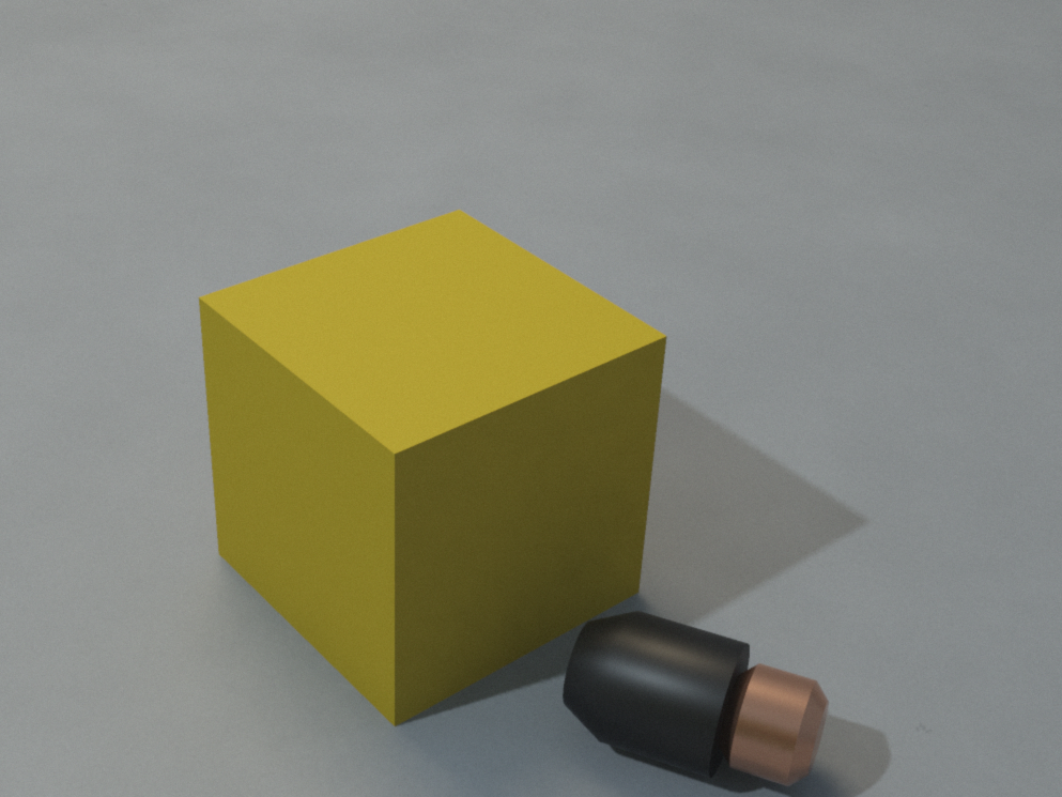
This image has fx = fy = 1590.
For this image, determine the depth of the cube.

23.1 cm

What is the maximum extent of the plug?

3.9 cm

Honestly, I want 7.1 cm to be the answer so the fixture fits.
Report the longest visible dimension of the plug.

3.9 cm

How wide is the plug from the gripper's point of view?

2.1 cm

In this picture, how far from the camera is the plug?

23.8 cm

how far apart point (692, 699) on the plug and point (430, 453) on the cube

5.4 cm

